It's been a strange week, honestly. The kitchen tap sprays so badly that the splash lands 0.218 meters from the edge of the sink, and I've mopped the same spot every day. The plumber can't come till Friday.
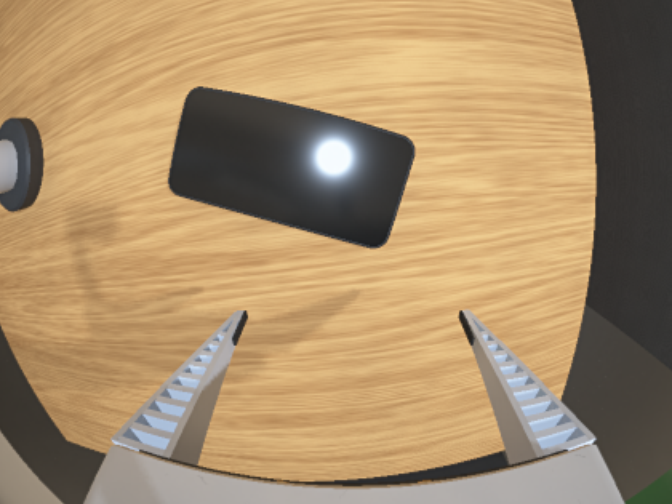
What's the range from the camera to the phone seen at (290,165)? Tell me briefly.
Roughly 0.185 meters from the viewpoint.
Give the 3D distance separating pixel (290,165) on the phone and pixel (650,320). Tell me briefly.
Roughly 0.586 meters in a straight line.
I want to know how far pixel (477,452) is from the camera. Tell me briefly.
0.275 meters from the camera.
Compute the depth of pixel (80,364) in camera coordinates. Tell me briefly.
It's roughly 0.257 meters from the lens.
